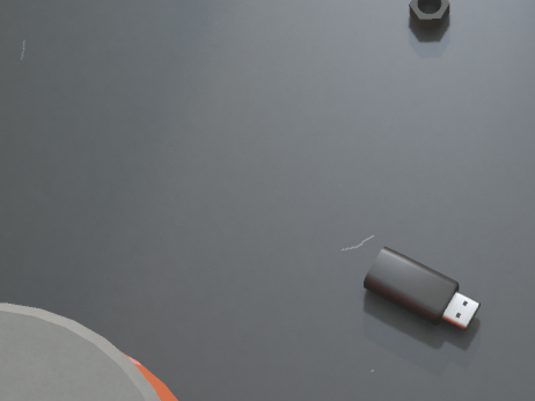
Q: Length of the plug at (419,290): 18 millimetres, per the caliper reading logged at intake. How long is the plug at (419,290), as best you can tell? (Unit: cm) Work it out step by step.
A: Actual span = 1.8 cm (given)
So the length is 1.8 cm.
